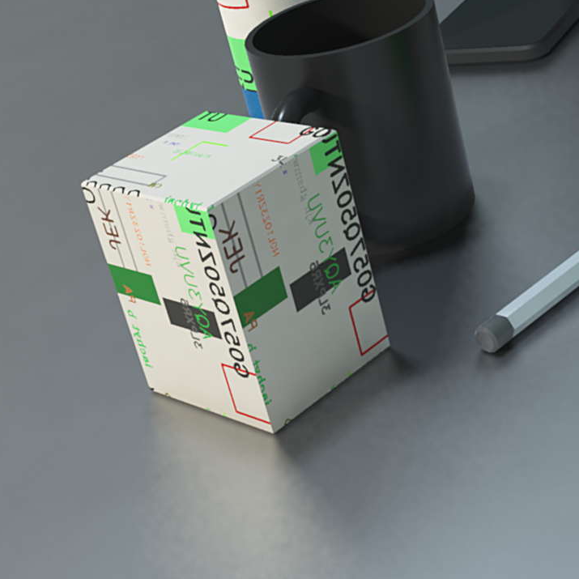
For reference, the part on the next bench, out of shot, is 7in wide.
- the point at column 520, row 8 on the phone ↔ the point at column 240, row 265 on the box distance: 14in
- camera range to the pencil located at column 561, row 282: 20in
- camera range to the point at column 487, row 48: 29in
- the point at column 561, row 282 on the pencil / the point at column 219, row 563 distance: 6in
